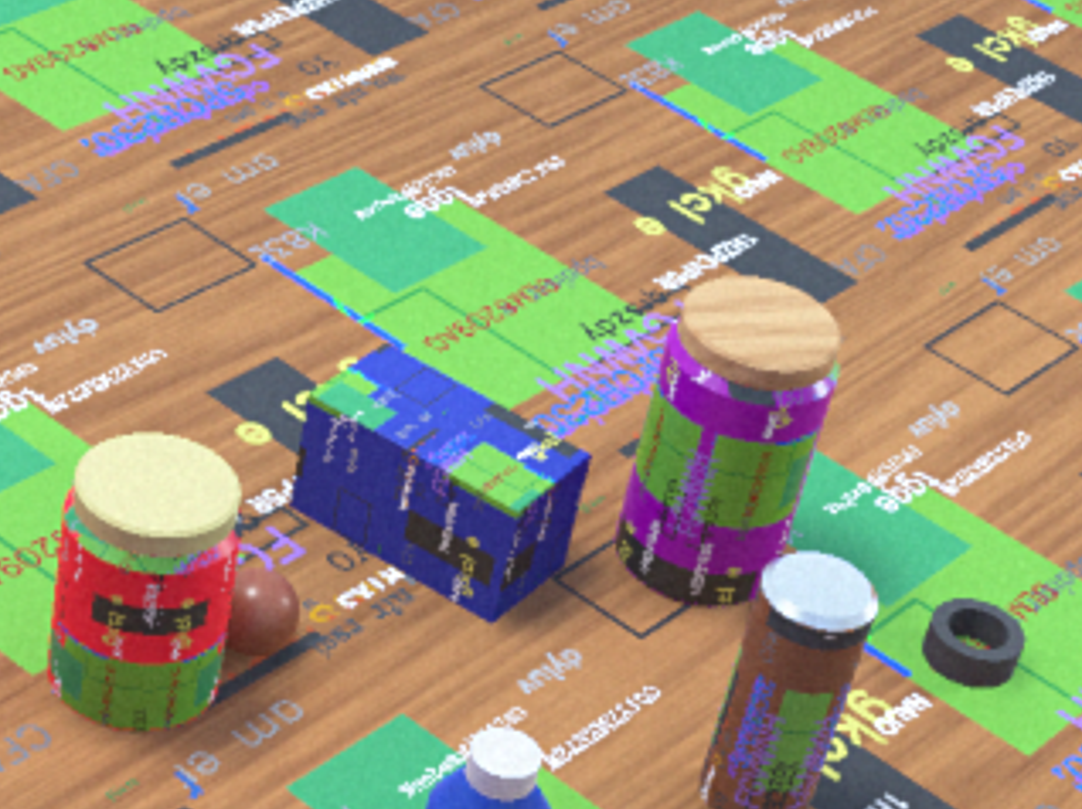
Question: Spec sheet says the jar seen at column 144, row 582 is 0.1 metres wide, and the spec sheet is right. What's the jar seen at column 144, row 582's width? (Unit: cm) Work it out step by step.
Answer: Real span ≈ 10.0 cm (as stated)
No estimate is needed, so the answer is 10.0 cm.
